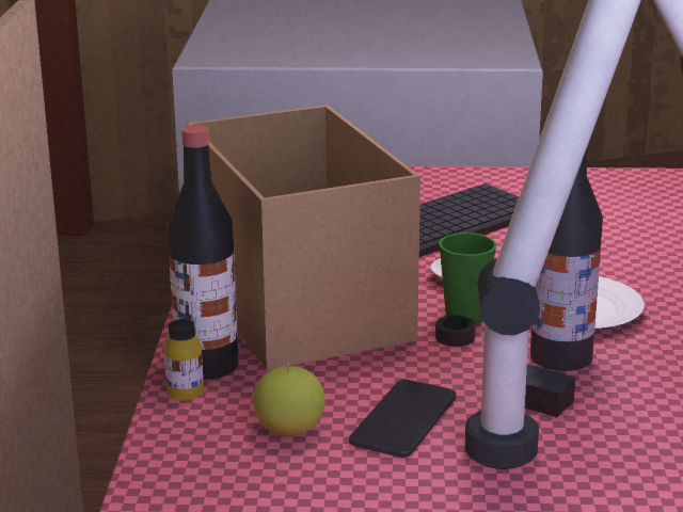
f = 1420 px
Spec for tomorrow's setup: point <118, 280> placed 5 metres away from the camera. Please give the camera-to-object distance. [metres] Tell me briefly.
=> 3.8 metres or so.
